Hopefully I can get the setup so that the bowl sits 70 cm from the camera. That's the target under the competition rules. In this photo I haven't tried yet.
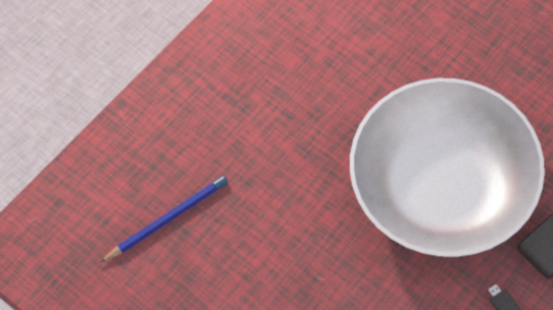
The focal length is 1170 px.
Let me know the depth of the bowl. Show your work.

Real span ~ 13.9 cm
Edge pixels: (350, 167), (543, 167)
Apparent span = 543 - 350 = 193 px
Distance from the camera = focal length * real span / apparent span = 1170 * 13.9 / 193 = 84.3 cm
